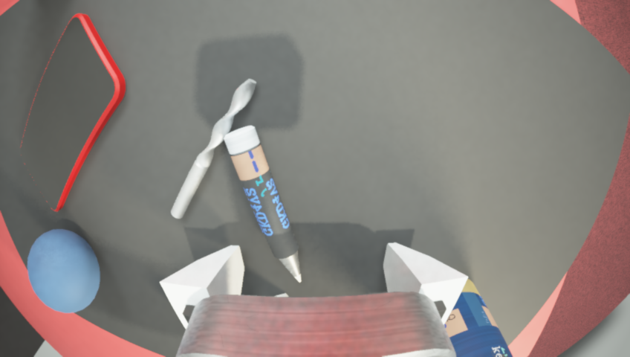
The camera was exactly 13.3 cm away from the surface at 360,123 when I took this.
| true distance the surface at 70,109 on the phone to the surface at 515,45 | 30 cm |
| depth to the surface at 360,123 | 13.3 cm |
